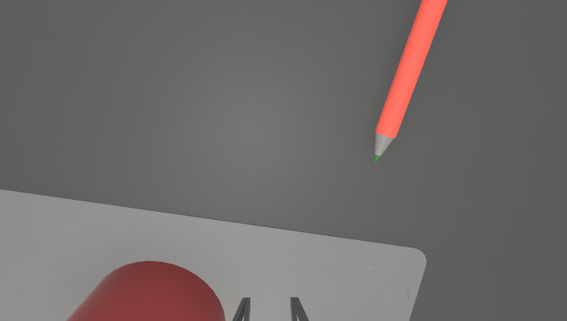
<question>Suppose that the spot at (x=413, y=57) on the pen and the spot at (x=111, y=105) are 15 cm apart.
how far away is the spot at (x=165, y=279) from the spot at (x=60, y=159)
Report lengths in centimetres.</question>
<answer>It comes to 8.6 centimetres.</answer>
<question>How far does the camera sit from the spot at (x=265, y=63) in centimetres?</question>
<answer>It's 15.8 centimetres away.</answer>
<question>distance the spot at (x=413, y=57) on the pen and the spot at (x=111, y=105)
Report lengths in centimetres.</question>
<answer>Using the given value, 15 centimetres.</answer>
